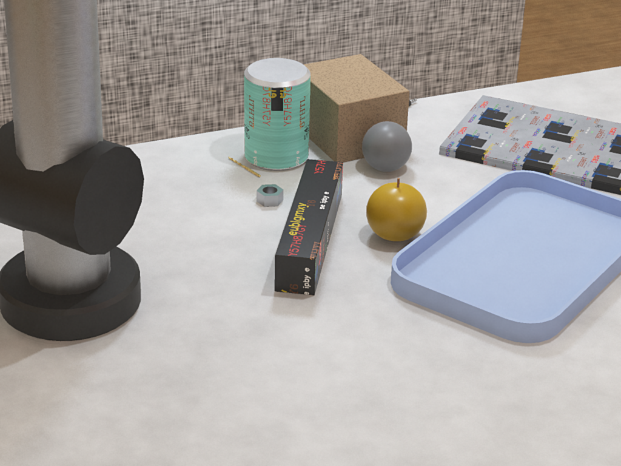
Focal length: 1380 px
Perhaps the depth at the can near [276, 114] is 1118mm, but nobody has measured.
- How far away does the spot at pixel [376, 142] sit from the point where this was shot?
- 1540mm
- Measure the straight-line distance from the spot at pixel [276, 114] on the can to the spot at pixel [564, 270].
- 364mm
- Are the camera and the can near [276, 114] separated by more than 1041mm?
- yes
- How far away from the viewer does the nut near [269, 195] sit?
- 1491mm
